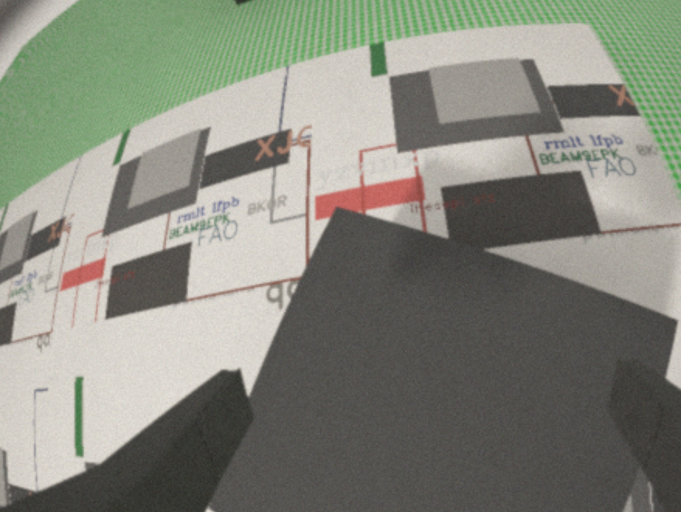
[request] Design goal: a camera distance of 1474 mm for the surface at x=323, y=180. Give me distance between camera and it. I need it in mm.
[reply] 297 mm
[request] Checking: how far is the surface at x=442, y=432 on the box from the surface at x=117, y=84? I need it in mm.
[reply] 2320 mm
